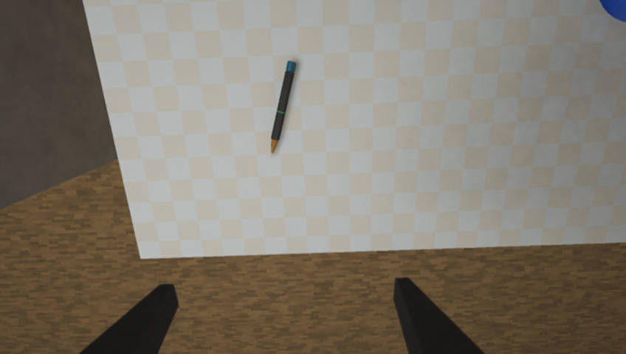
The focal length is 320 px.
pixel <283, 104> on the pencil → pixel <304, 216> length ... 119 millimeters
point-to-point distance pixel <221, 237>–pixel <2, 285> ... 1532 millimeters
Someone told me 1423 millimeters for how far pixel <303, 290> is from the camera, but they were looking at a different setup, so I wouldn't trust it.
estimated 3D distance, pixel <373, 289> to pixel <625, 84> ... 1139 millimeters
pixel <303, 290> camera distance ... 1308 millimeters
